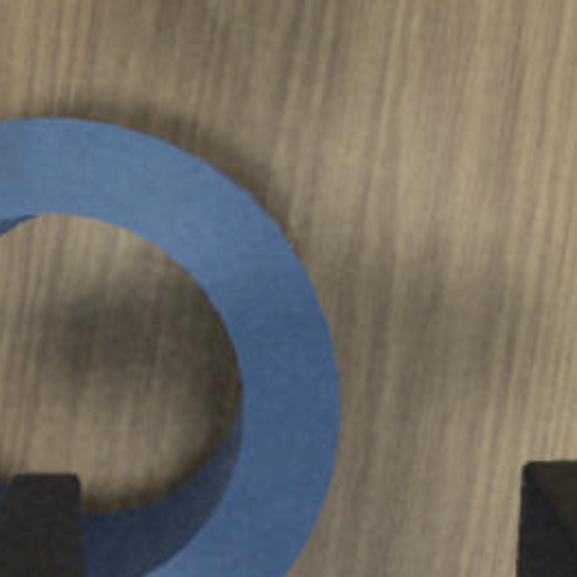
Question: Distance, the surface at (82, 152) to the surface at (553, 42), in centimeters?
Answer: Roughly 11.9 cm

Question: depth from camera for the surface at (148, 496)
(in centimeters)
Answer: Roughly 23.8 cm

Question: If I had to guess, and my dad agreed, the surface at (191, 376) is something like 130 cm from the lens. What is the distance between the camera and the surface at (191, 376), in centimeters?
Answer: Roughly 23.5 cm

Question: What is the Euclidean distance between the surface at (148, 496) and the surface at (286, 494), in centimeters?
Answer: Roughly 6 cm

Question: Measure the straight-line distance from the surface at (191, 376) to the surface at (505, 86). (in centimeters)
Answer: Roughly 10.4 cm

